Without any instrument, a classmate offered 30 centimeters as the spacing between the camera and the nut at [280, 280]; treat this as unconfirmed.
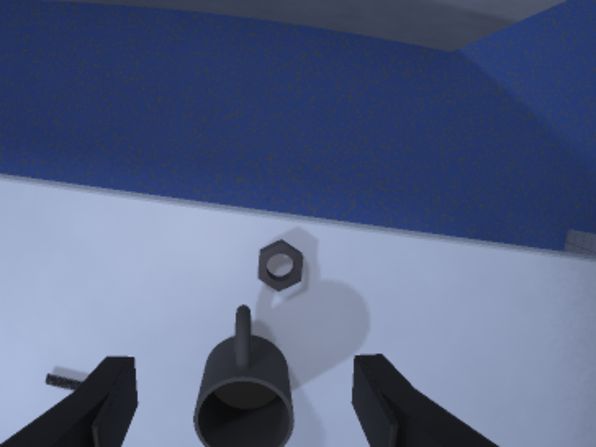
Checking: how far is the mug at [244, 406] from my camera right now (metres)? around 0.428m
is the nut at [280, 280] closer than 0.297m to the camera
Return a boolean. false
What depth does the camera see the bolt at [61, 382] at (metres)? around 0.406m
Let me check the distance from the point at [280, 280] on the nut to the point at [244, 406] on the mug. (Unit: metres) around 0.114m
